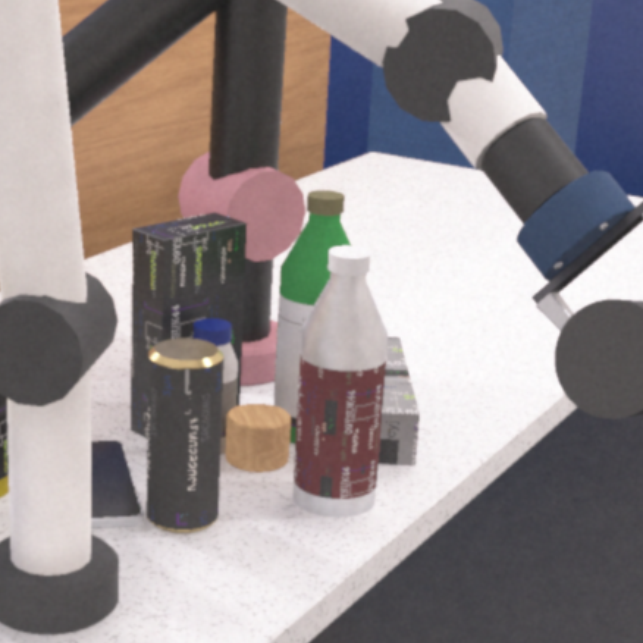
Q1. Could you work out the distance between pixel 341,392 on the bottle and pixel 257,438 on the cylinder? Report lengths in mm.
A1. Close to 116 mm.

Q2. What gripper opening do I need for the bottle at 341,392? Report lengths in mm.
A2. Maybe 61 mm.

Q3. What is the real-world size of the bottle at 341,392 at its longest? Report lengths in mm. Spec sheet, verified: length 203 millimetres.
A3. Using the given value, 203 mm.

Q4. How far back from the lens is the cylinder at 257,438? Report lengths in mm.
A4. The camera is 1190 mm from the cylinder at 257,438.

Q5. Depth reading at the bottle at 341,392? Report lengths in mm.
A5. That's 1097 mm.

